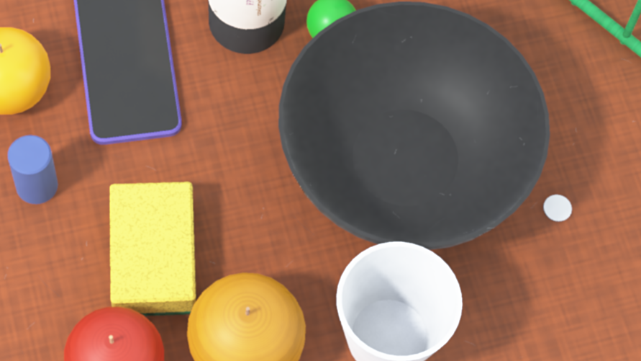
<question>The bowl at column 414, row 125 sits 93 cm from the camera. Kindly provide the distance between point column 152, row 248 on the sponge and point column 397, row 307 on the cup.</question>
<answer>I get 13.3 cm.</answer>
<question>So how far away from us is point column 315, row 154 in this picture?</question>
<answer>The camera is 90.7 cm from point column 315, row 154.</answer>
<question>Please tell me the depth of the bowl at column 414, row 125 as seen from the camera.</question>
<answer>It's 93 cm, as stated.</answer>
